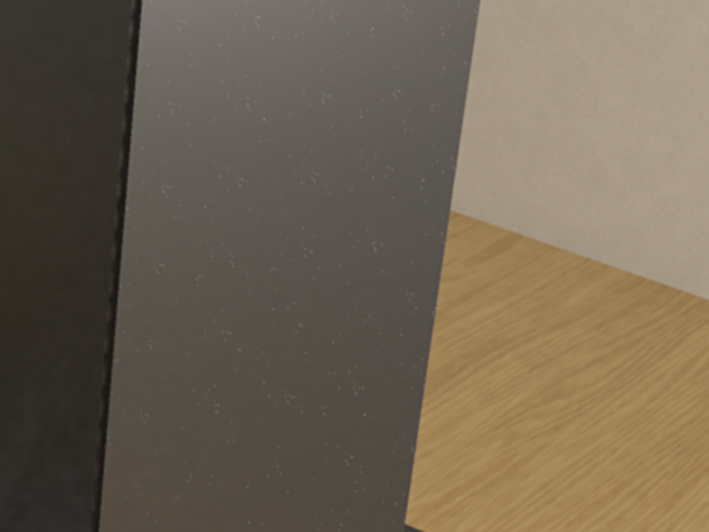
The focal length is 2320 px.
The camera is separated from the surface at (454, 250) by 5.1 meters.
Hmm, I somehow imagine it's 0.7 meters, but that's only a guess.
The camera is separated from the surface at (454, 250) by 5.1 meters.
